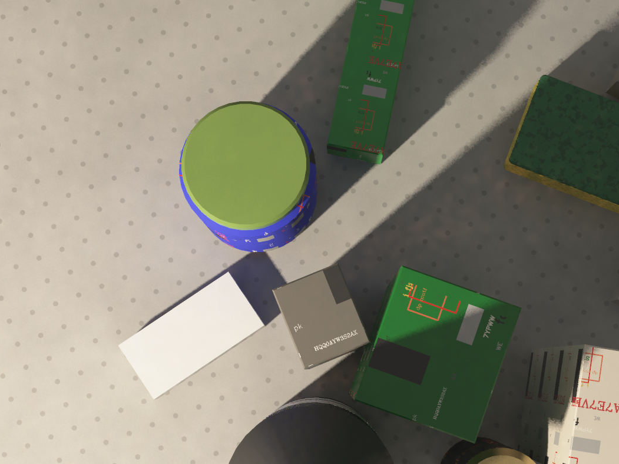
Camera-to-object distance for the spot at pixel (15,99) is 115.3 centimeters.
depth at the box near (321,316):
89.4 centimeters.
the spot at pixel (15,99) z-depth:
115.3 centimeters.
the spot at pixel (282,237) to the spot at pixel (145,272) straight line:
13.7 centimeters.
